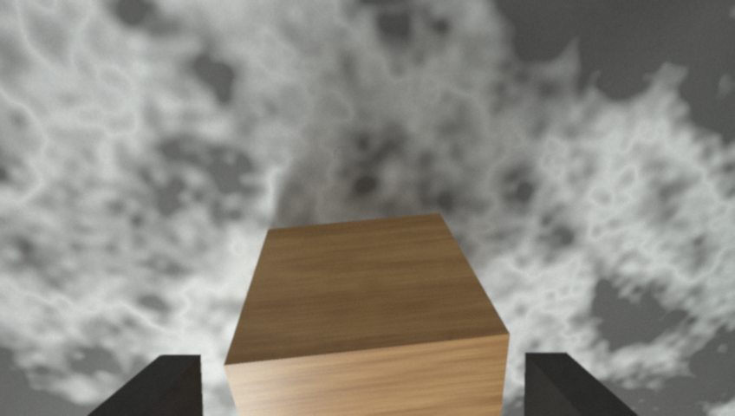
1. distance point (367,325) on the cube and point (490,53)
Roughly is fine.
About 8 centimeters, straight-line.
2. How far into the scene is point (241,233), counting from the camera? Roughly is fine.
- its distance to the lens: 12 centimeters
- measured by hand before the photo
Using the given value, 12 centimeters.
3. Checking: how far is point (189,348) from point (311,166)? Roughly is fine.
I get 8 centimeters.
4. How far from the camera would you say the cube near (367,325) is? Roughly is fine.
That's 8 centimeters.
